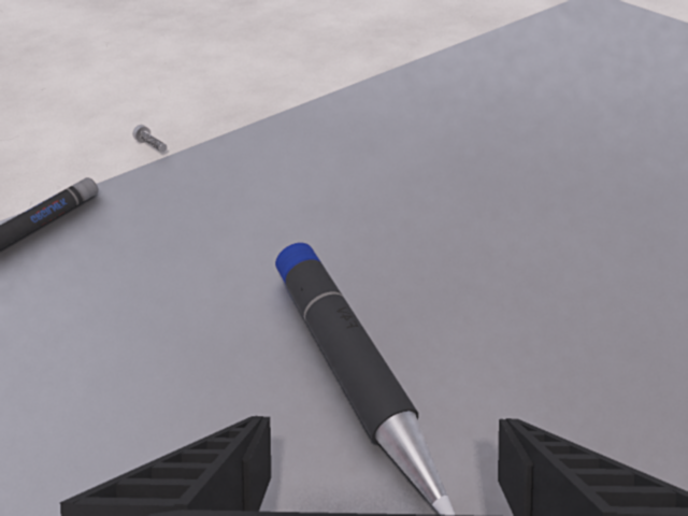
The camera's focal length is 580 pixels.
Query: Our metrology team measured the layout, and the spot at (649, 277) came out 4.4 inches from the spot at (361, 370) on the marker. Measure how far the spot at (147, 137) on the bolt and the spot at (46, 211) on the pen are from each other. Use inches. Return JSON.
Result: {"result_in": 2.4}
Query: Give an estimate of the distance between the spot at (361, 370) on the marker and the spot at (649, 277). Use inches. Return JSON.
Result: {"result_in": 4.4}
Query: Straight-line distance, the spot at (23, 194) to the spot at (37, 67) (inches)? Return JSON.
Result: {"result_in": 4.9}
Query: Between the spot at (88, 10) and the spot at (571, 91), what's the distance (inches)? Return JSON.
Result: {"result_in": 12.3}
